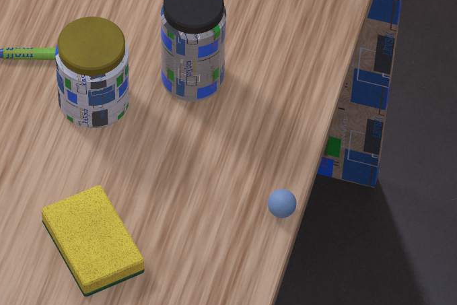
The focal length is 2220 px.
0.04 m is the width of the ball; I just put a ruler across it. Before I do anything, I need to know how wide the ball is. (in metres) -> 0.04
